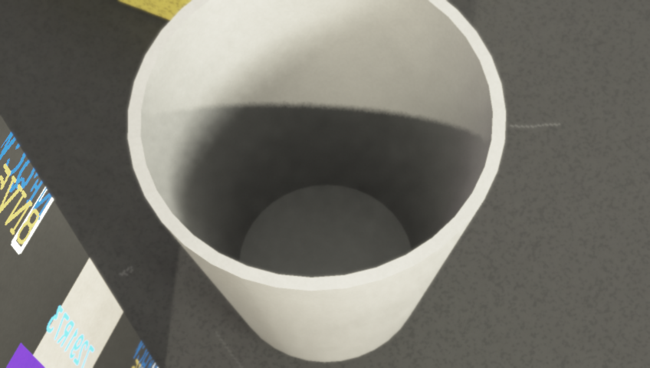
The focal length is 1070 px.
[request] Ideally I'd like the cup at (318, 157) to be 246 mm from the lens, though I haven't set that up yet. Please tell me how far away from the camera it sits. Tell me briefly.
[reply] The depth of the cup at (318, 157) is 334 mm.
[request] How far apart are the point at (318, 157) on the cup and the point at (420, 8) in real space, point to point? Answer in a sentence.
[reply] A straight line from the point at (318, 157) on the cup to the point at (420, 8) would be 84 mm long.
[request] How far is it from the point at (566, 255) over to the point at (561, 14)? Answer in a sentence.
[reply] The distance from the point at (566, 255) to the point at (561, 14) is 91 mm.
